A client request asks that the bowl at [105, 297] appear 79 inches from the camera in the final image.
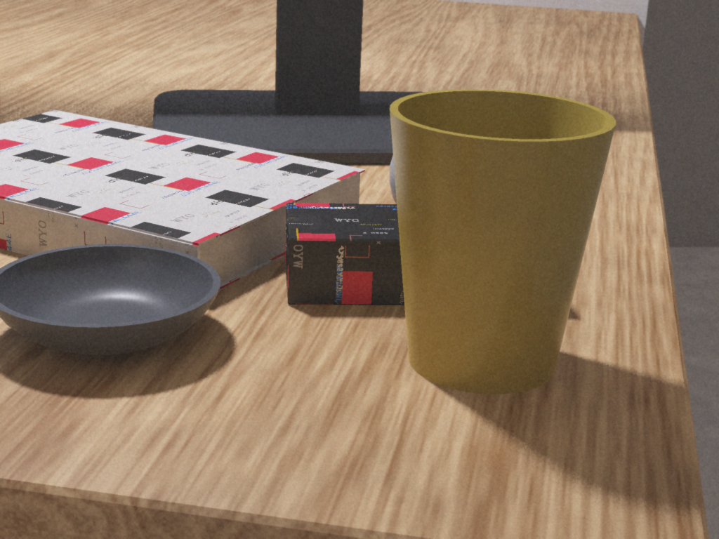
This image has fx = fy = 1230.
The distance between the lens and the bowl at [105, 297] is 20.4 inches.
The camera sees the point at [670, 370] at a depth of 19 inches.
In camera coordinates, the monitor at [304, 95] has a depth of 32.3 inches.
